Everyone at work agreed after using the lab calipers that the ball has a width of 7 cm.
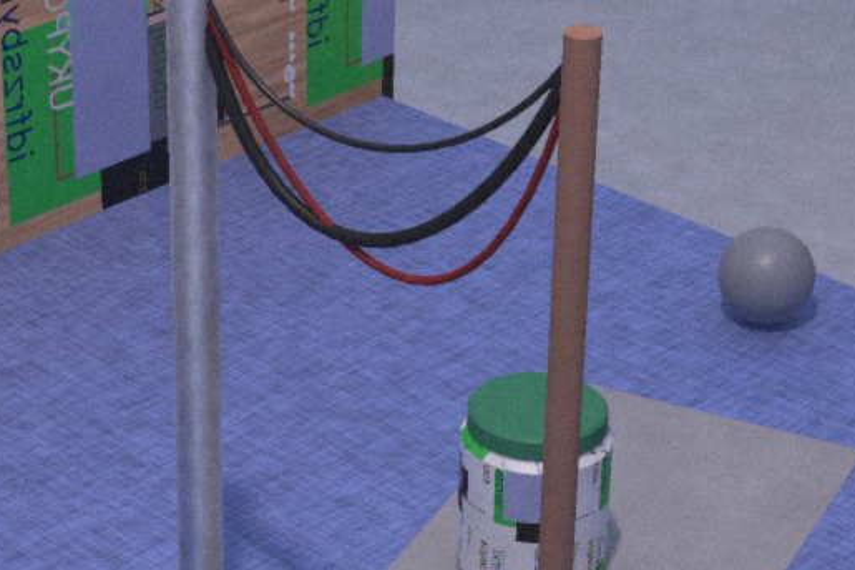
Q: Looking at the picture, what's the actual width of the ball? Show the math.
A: True size ≈ 7.0 cm, as given
No estimate is needed, so the answer is 7.0 cm.
